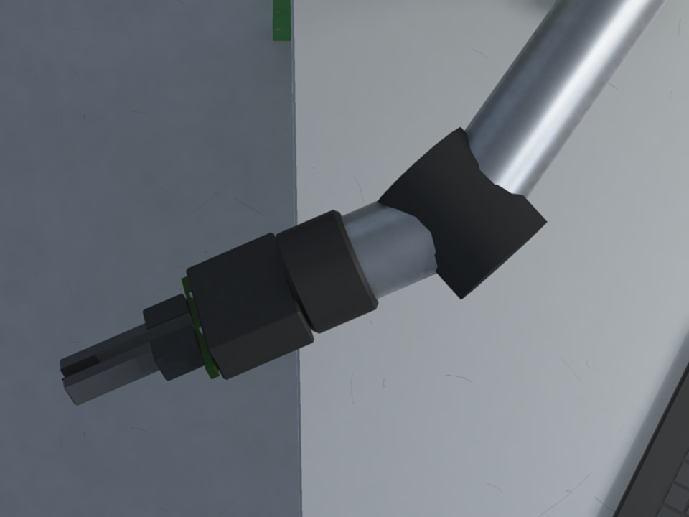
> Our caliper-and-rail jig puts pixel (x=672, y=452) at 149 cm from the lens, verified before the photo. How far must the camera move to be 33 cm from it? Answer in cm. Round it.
116 cm
